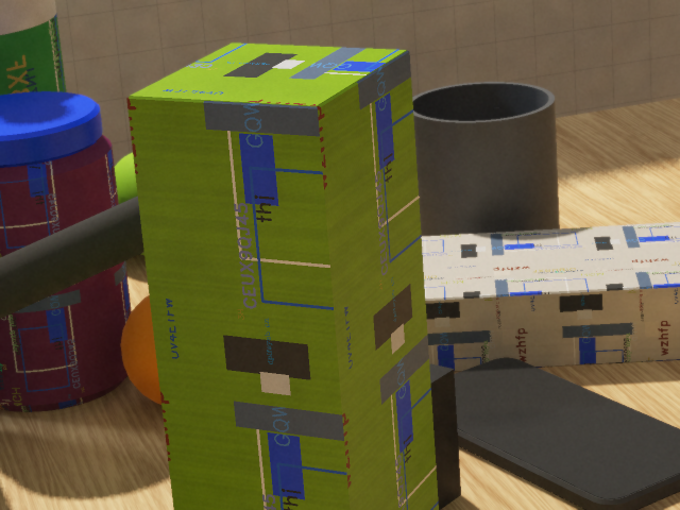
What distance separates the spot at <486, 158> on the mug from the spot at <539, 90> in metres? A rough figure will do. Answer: 0.07
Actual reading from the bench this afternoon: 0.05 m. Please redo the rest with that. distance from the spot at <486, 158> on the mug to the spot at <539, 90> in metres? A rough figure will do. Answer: 0.05
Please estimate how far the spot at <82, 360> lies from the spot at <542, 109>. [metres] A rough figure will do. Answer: 0.2
